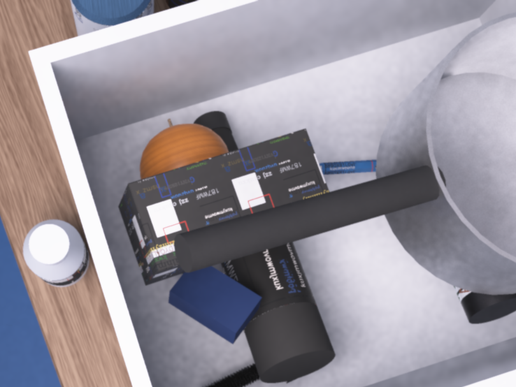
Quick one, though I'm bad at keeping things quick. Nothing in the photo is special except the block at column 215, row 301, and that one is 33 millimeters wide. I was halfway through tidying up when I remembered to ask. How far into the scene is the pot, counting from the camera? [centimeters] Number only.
55.4

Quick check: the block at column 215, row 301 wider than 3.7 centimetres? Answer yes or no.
No.

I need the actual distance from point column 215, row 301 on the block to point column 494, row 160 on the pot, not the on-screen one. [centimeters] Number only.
18.2

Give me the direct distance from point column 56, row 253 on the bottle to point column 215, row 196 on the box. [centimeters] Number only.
11.5

